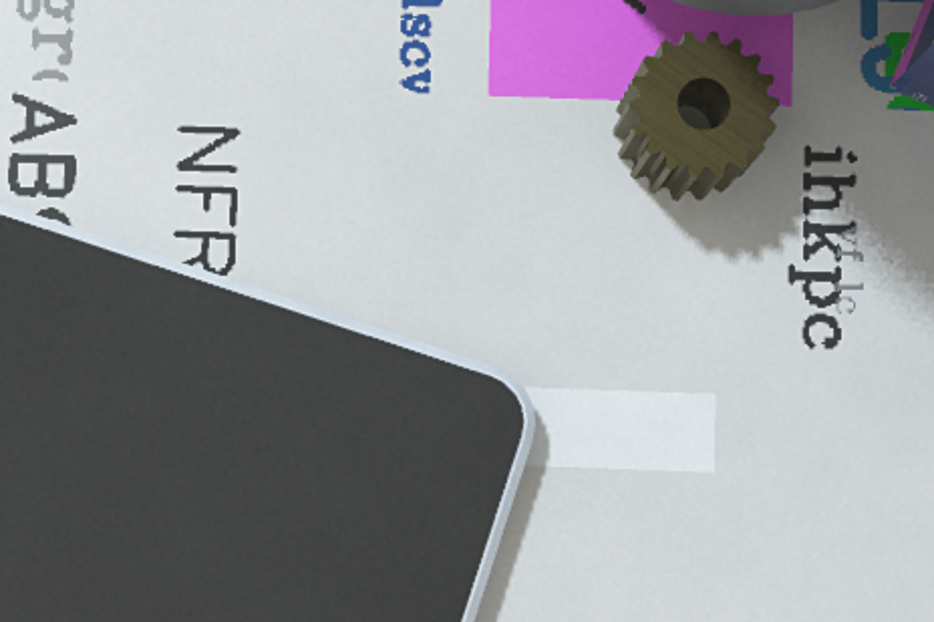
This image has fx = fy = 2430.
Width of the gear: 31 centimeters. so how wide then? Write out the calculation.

31 centimeters can't be right, so I'll go by the picture.
Distance ≈ 39.4 cm
Endpoints: (638, 71), (752, 162)
Span in pixels = √((752 − 638)² + (162 − 71)²) = 146 px
Actual span = distance × span in pixels ÷ focal length = 39.4 × 146 ÷ 2430 = 2.4 cm
